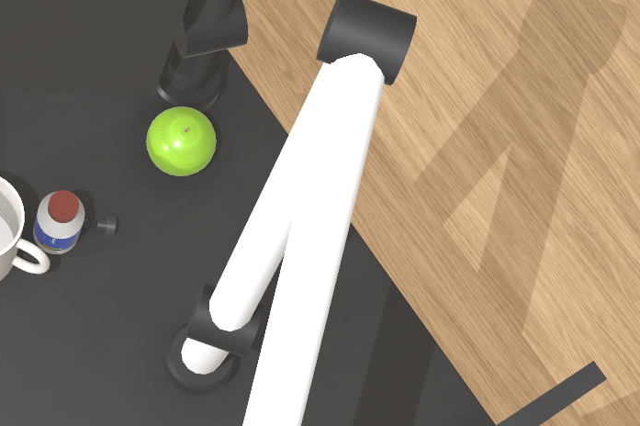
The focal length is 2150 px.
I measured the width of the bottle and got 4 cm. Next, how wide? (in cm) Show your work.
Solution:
Real size ≈ 4.0 cm (as stated)
There's nothing to calculate: the width is 4.0 cm.
